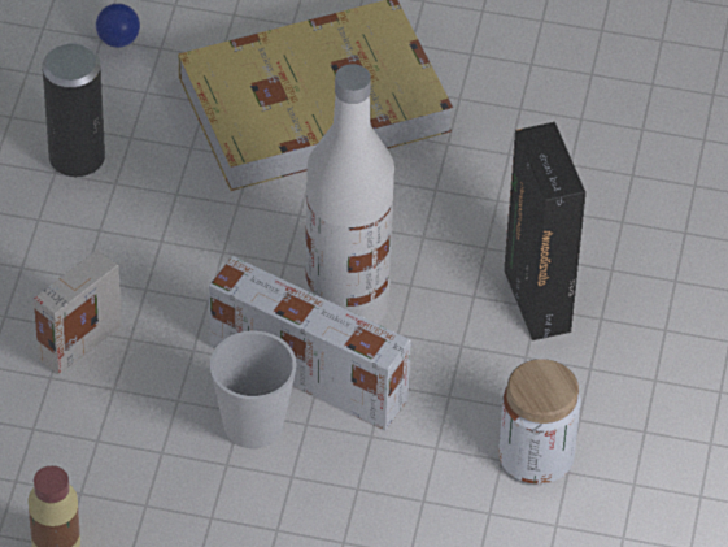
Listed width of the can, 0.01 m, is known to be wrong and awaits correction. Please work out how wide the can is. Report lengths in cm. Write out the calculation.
Distance ~ 331.2 cm
Edges: (46, 112), (101, 109)
Size in the image = sqrt((101 - 46)**2 + (112 - 109)**2) = 55 px
Focal length ~ 3620 px
Real size = distance * size in the image / focal length = 331.2 * 55 / 3620 = 5.0 cm
